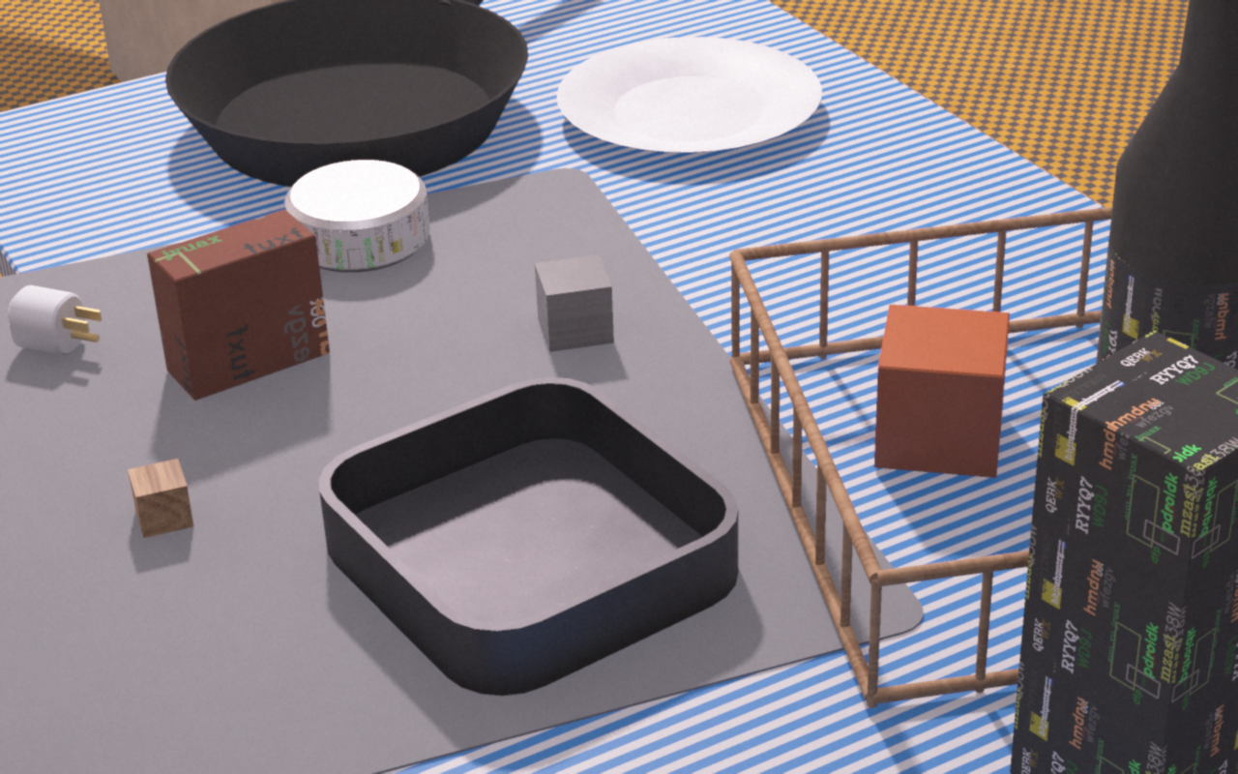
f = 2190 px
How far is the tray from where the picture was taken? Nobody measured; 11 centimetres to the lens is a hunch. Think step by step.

Actual span ≈ 16.6 cm
Edges: (373, 603), (683, 455)
Apparent span = √((683 − 373)² + (603 − 455)²) = 344 px
Depth = focal length × actual span / apparent span = 2190 × 16.6 / 344 = 105.7 cm
